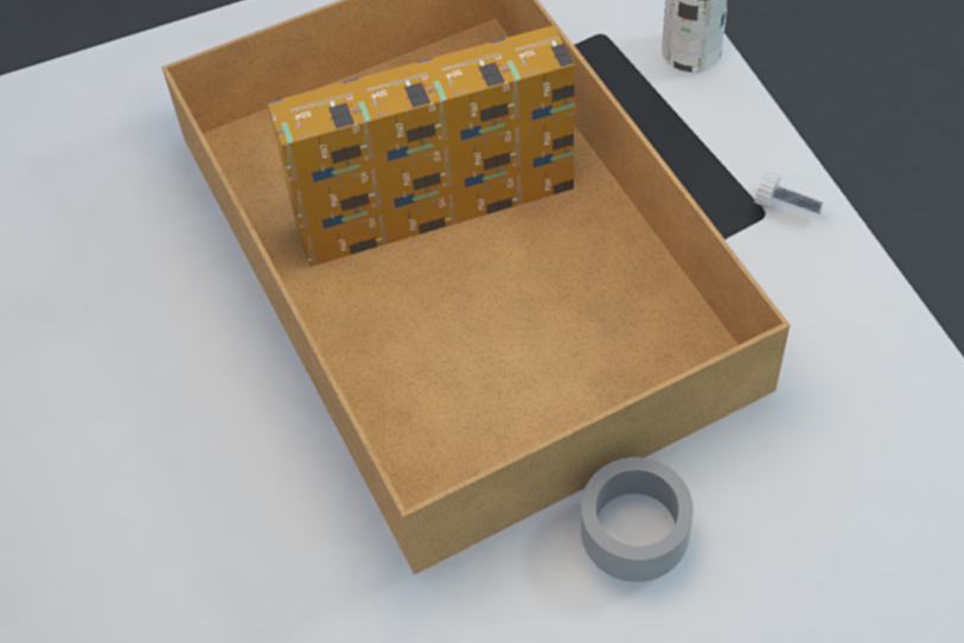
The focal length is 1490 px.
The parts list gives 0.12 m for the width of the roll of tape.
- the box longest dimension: 0.36 m
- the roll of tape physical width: 0.12 m
